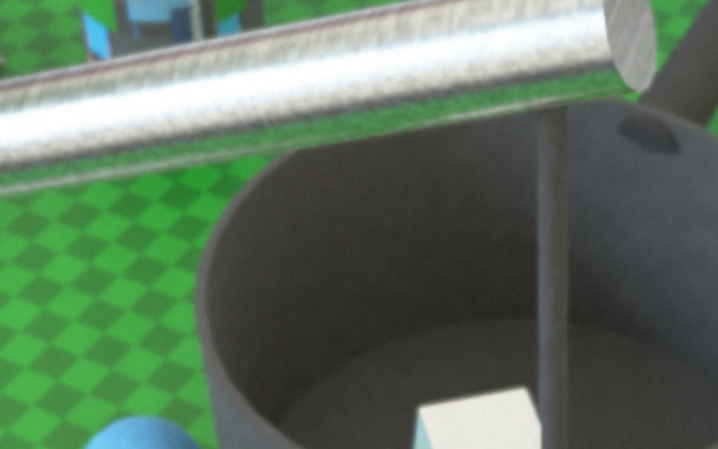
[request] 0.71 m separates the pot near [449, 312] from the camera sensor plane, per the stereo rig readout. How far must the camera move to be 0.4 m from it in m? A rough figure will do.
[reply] 0.31 m
